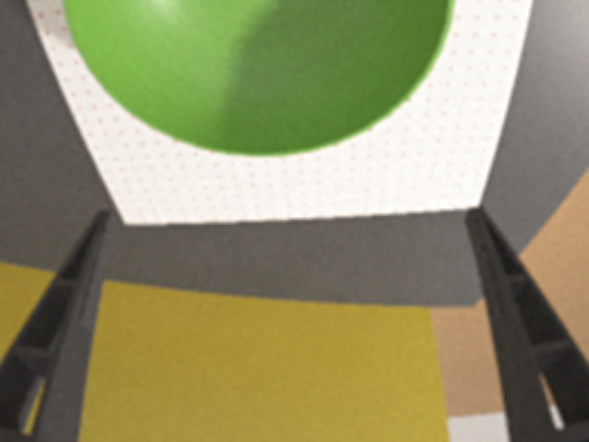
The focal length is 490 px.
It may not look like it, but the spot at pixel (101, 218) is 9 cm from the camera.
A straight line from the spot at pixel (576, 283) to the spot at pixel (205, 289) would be 196 cm long.
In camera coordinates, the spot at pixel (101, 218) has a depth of 9 cm.
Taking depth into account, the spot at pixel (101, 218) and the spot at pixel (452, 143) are 22 cm apart.
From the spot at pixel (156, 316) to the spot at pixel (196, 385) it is 9 cm.
